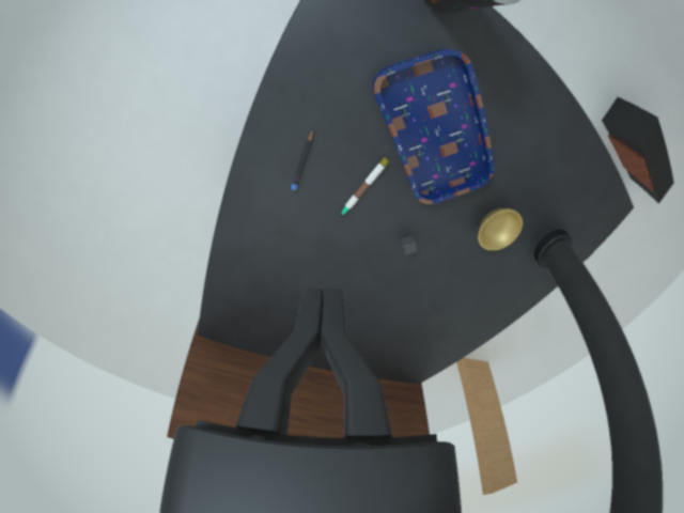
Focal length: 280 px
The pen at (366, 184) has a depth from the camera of 0.36 m.
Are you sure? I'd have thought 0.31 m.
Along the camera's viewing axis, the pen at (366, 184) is 0.36 m out.
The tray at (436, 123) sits 0.3 m from the camera.
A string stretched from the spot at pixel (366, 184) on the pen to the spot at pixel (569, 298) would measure 0.39 m.
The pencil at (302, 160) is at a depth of 0.33 m.
